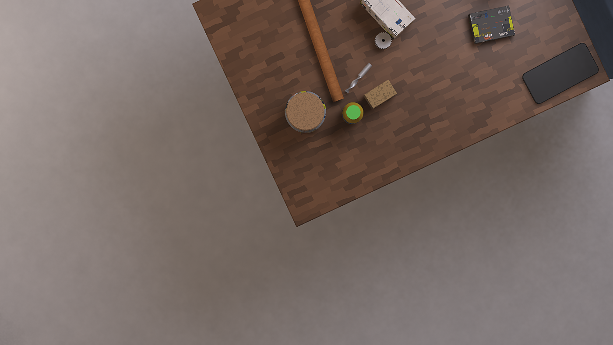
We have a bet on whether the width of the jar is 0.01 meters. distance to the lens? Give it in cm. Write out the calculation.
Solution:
True size ~ 8.6 cm
Edge pixels: (285, 112), (325, 112)
Apparent size = 325 - 285 = 40 px
Focal length ~ 1300 px
Depth = focal length * true size / apparent size = 1300 * 8.6 / 40 = 279.5 cm
